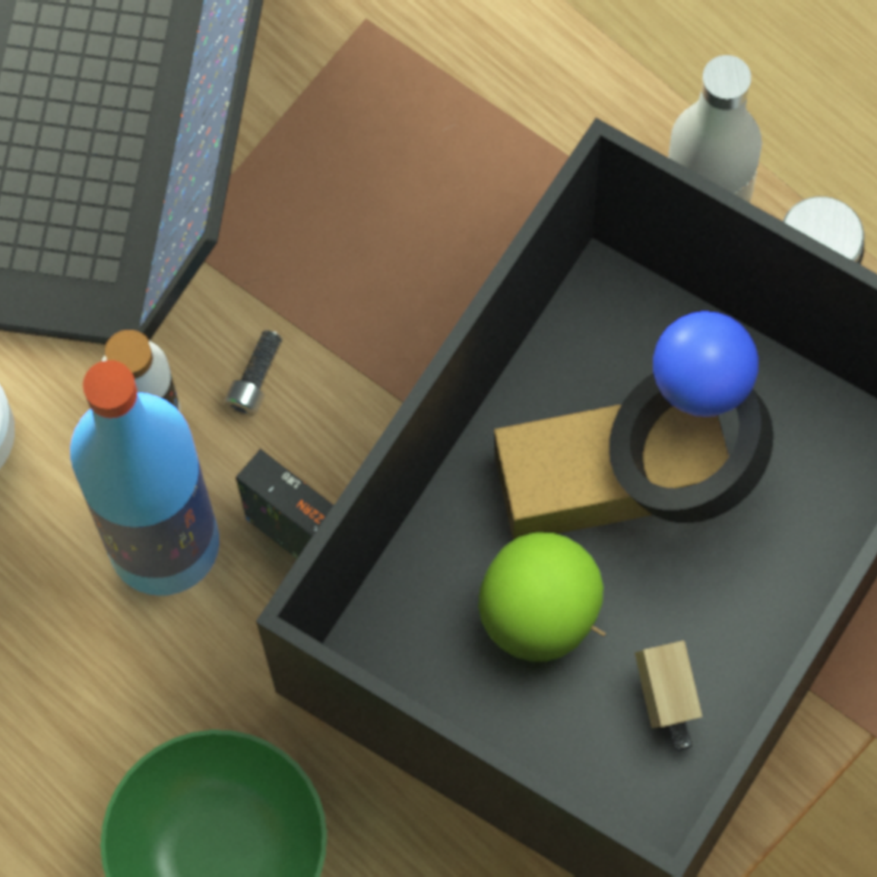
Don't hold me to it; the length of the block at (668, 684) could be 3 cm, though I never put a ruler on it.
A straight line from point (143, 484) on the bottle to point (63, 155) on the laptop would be 38 cm long.
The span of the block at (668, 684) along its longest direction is 5 cm.
